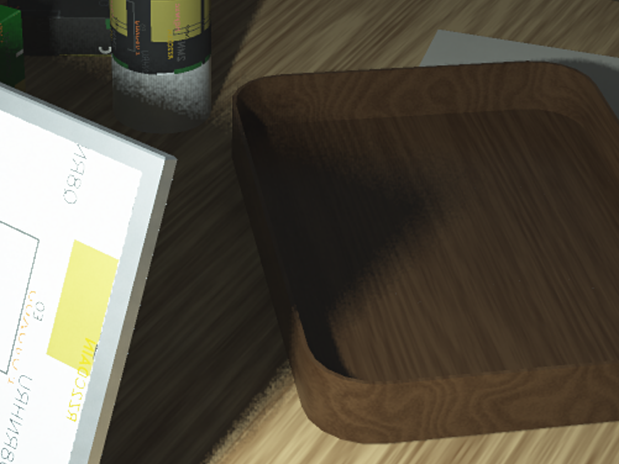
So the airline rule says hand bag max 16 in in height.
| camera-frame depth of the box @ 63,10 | 47.2 in |
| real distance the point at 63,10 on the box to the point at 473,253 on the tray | 13.5 in |
